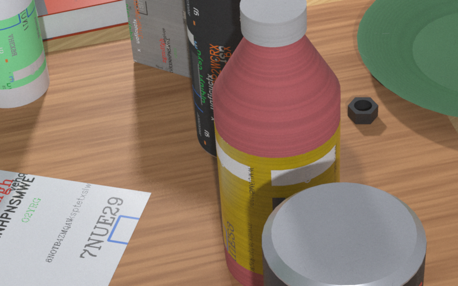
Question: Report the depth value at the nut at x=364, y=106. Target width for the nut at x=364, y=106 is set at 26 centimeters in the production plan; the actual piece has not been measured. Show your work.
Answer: Physical size ≈ 1.8 cm
Opposite edges: (347, 110), (378, 110)
Size in pixels = 378 - 347 = 31 px
Focal length ≈ 1150 px
Distance = focal length · physical size / size in pixels = 1150 · 1.8 / 31 = 66.8 cm
